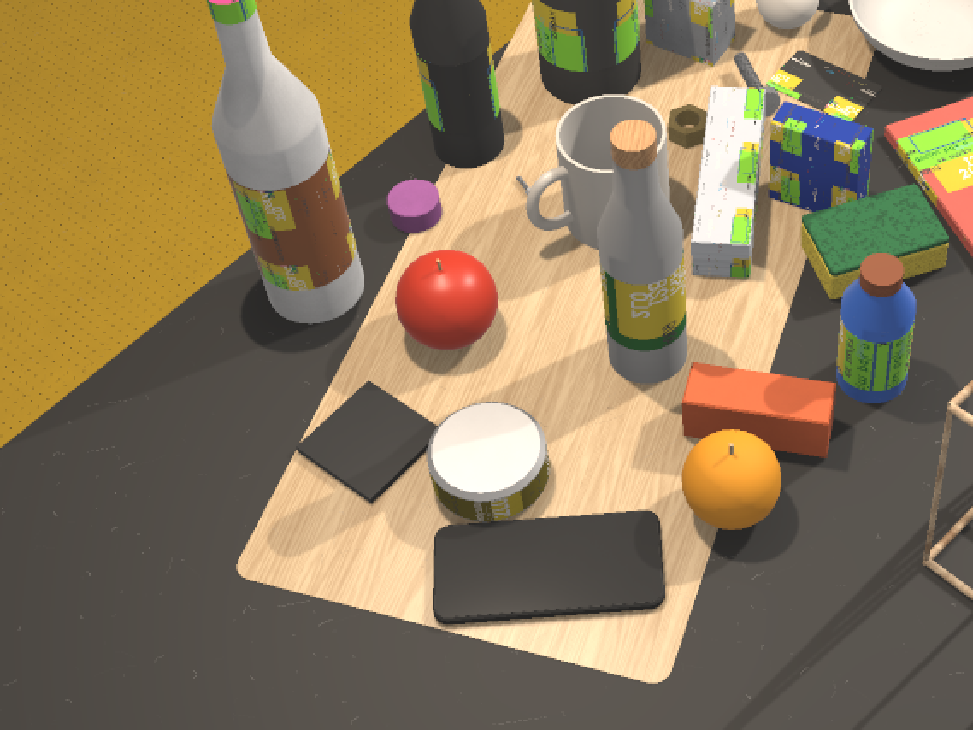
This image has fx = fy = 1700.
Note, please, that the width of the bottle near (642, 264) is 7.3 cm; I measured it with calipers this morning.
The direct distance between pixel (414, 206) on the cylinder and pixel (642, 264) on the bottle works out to 35.2 cm.
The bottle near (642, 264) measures 7.3 cm across.
